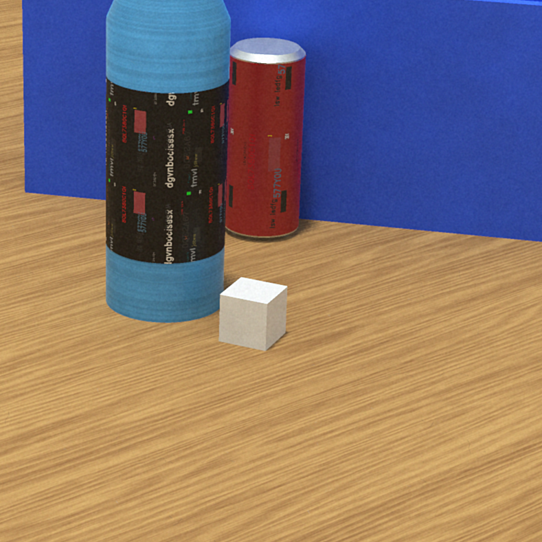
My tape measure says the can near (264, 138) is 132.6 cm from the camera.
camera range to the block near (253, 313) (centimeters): 117.9
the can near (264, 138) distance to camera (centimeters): 132.6
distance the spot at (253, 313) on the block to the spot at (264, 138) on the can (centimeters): 18.7
